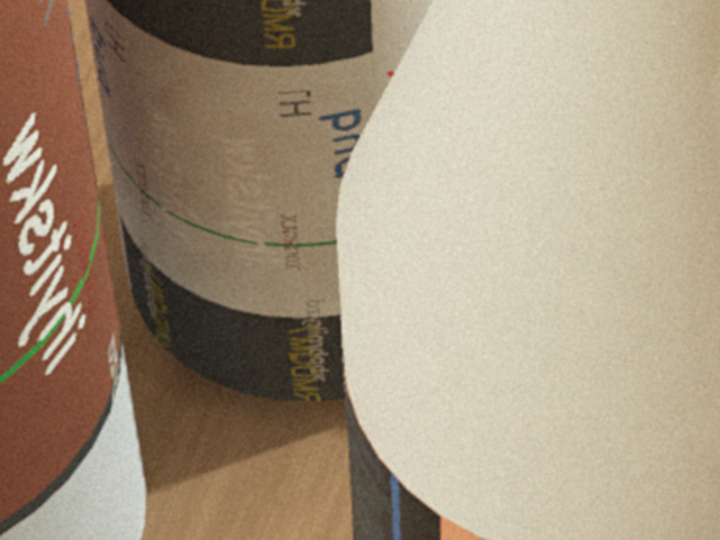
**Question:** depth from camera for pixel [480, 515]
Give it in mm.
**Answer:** 297

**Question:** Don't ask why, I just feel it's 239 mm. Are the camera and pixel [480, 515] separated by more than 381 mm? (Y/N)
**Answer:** N

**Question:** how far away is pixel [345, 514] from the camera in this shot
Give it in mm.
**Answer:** 439

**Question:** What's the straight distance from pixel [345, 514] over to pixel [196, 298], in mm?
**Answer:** 42

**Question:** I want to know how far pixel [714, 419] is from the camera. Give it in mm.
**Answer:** 279

